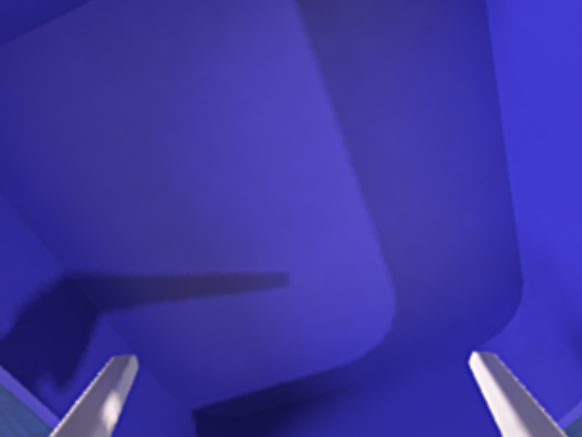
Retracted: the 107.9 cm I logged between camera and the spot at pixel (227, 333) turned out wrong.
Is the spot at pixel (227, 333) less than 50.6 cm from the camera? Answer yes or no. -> yes
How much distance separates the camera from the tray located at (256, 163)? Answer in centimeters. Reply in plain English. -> In camera coordinates, the tray located at (256, 163) has a depth of 14.4 cm.
